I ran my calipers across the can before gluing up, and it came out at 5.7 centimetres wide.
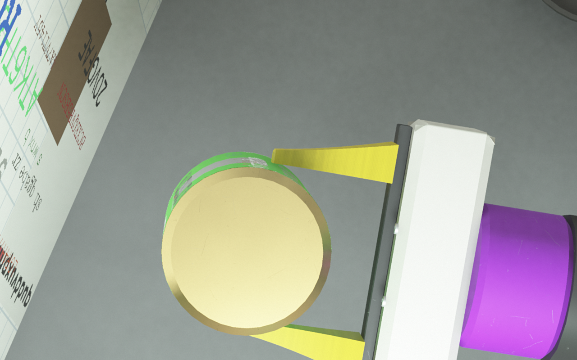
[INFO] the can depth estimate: 60.3 centimetres
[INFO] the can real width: 5.7 centimetres
